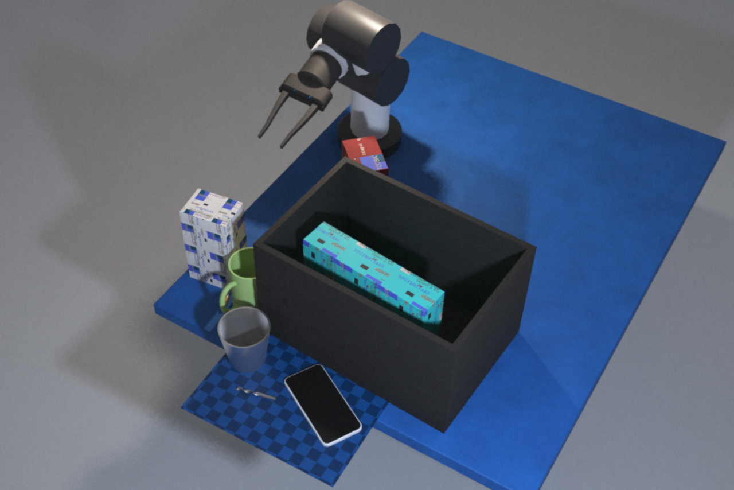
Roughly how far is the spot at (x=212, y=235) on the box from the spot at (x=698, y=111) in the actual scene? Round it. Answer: 2.1 m
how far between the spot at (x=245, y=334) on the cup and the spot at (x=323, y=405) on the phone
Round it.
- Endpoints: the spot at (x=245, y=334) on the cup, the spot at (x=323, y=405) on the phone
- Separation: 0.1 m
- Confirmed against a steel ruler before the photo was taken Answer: 0.1 m
